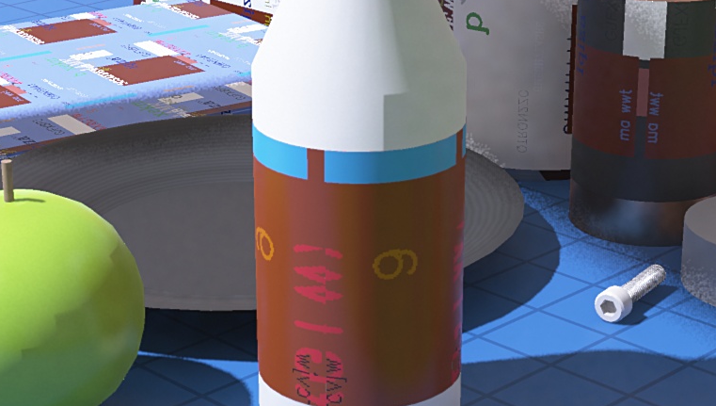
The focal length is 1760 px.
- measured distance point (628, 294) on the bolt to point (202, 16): 33.3 centimetres.
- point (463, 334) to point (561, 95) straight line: 13.4 centimetres.
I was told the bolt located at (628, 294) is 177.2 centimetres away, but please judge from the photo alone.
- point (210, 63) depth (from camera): 70.8 centimetres.
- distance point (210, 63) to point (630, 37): 22.3 centimetres.
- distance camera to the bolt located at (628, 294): 50.2 centimetres.
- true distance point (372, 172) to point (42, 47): 36.5 centimetres.
